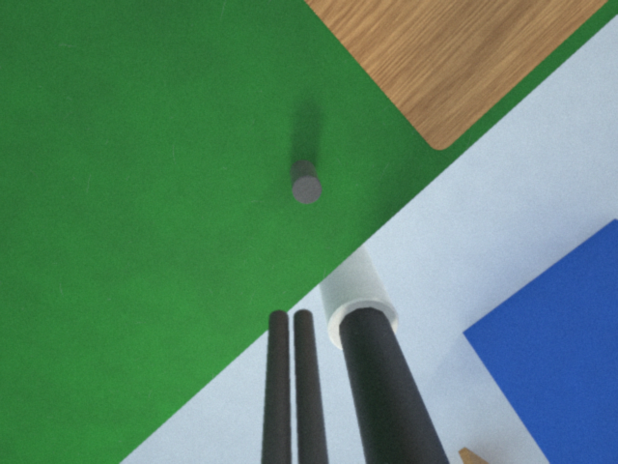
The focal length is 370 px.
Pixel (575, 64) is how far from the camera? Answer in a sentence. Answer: It's about 1150 millimeters away.
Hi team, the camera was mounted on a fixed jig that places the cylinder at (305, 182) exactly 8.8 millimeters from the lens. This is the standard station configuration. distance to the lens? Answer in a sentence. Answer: That 8.8 millimeters doesn't fit this picture. I'd estimate 335 millimeters.
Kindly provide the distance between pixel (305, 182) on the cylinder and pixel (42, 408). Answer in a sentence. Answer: That's roughly 482 millimeters.
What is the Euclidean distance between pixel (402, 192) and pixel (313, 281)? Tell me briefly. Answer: ~147 millimeters
